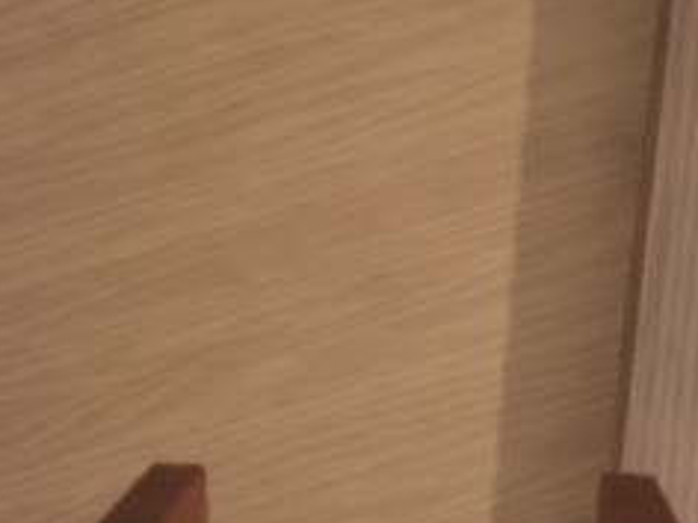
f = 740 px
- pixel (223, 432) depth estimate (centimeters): 25.5
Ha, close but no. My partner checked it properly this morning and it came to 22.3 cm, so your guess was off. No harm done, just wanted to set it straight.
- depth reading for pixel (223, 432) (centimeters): 22.3
